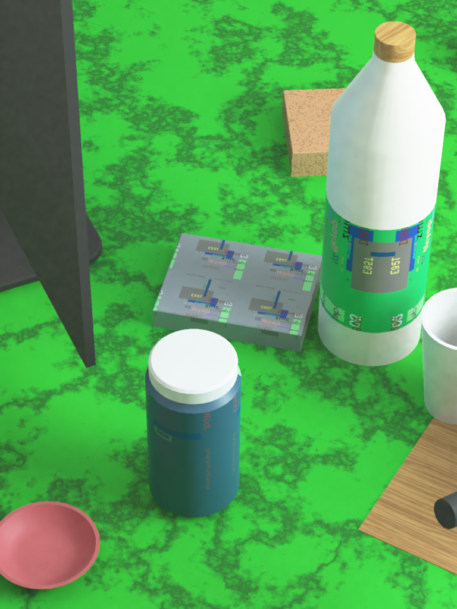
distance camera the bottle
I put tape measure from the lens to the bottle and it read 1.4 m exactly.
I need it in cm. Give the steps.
Depth = 140.0 cm (as stated)
No estimate is needed, so the answer is 140.0 cm.
